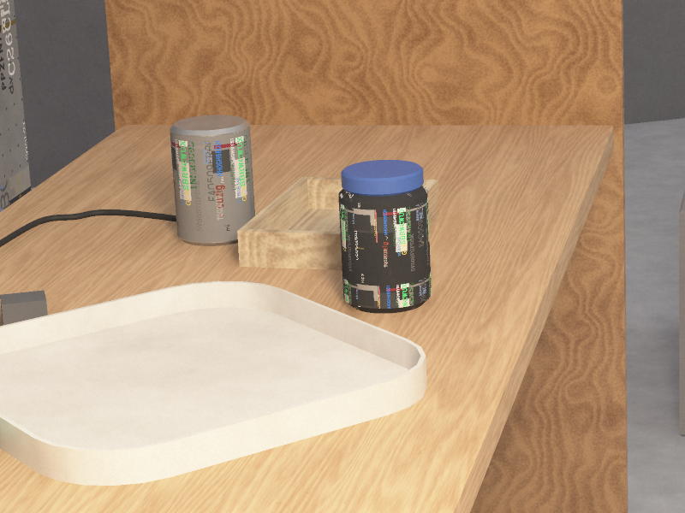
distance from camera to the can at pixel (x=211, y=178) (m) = 1.9
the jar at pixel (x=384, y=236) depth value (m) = 1.67
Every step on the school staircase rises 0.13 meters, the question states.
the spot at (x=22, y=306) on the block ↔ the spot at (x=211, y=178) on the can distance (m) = 0.27
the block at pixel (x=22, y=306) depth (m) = 1.7
